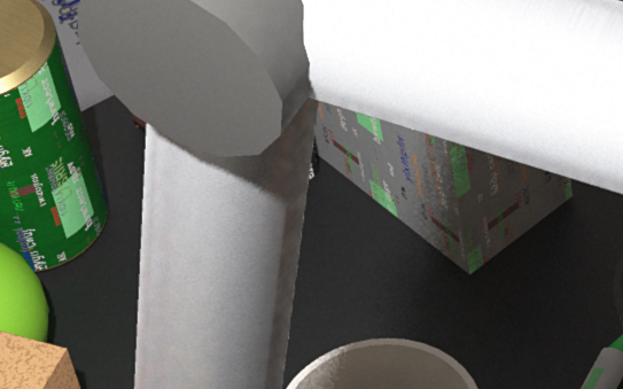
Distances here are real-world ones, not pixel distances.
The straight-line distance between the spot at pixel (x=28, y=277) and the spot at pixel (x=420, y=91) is 557 millimeters.
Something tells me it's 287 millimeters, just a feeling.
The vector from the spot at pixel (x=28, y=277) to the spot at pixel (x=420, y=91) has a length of 557 millimeters.
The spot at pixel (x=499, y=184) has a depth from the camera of 1210 millimeters.
